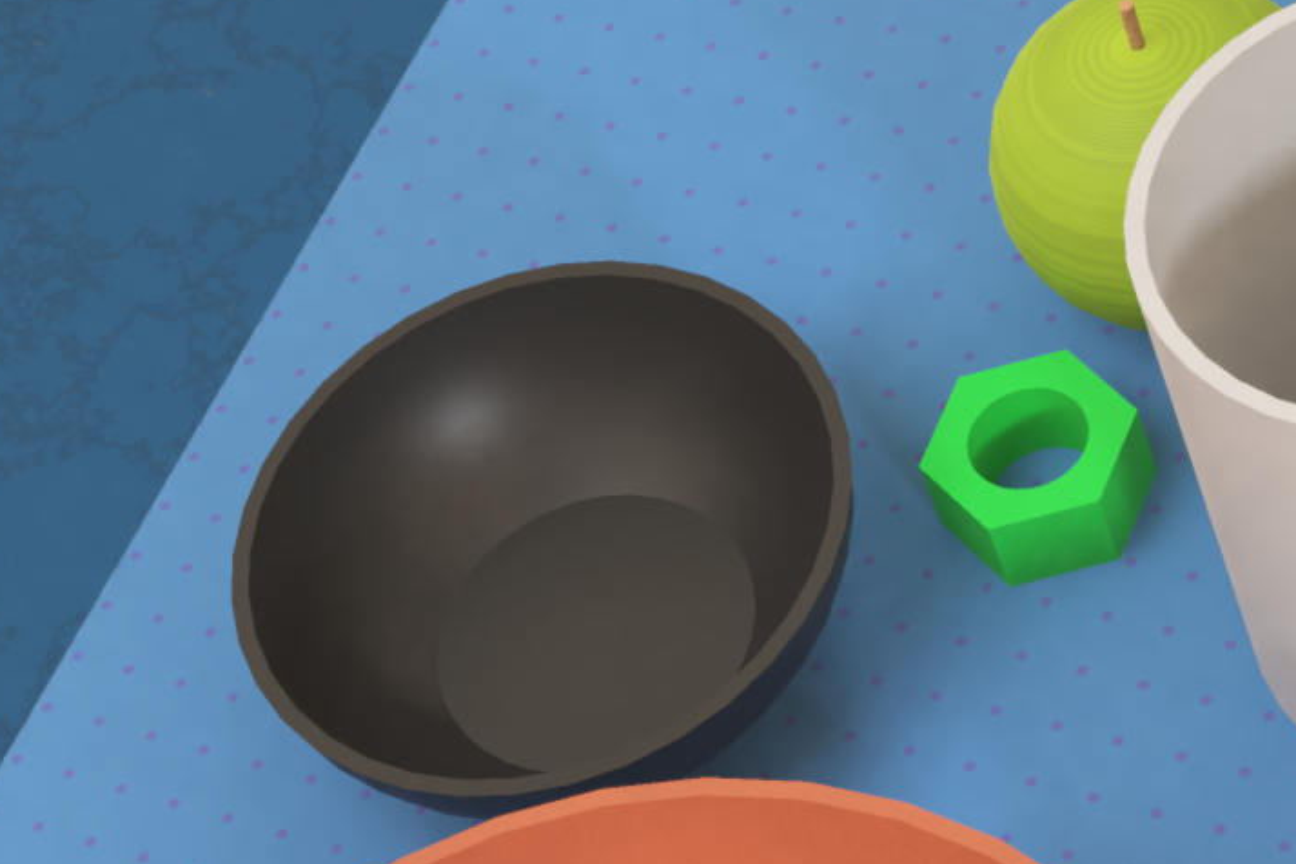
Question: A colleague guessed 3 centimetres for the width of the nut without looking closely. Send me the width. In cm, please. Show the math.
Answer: Depth ≈ 79.5 cm
Opposite edges: (932, 496), (1146, 440)
Span in the image = √((1146 − 932)² + (496 − 440)²) = 221 px
Focal length ≈ 4870 px
Real span = depth × span in the image / focal length = 79.5 × 221 / 4870 = 3.6 cm
